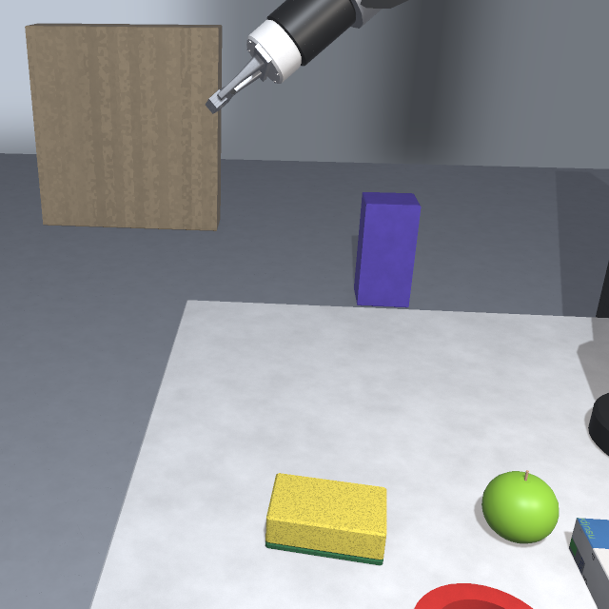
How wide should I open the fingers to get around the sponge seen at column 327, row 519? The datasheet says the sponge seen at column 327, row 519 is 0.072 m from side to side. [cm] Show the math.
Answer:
True span ≈ 7.2 cm, as given
There's nothing to calculate: the width is 7.2 cm.
